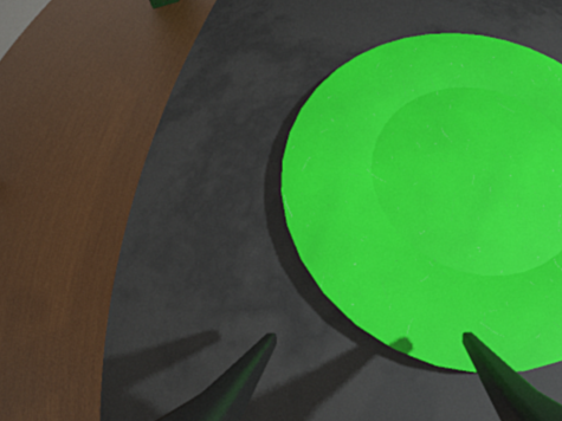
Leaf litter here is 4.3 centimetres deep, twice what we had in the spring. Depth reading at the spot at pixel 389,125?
Roughly 22.2 centimetres from the viewpoint.
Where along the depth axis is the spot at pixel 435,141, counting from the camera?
Maybe 20.7 centimetres.
